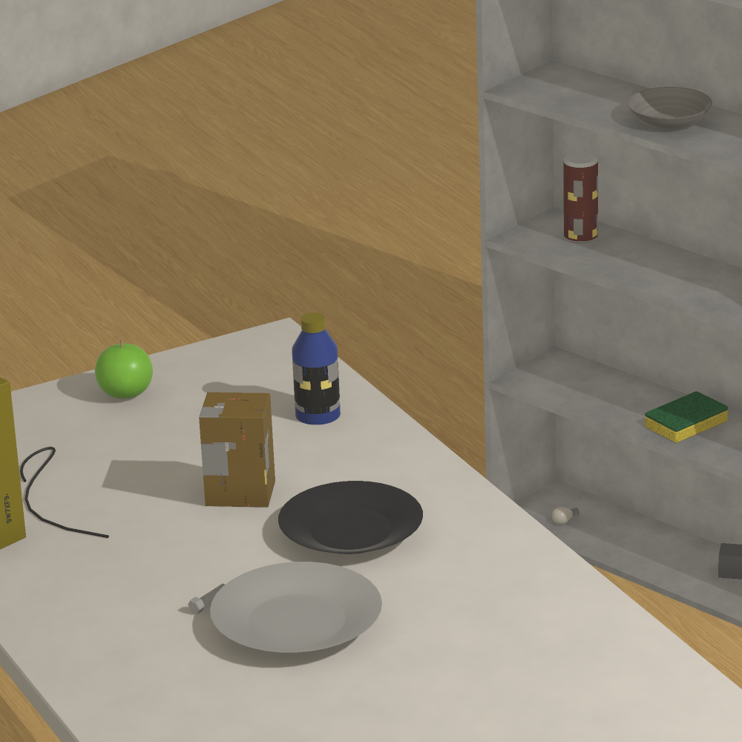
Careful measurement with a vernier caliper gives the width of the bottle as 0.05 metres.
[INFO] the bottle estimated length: 0.13 metres
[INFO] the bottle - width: 0.05 metres
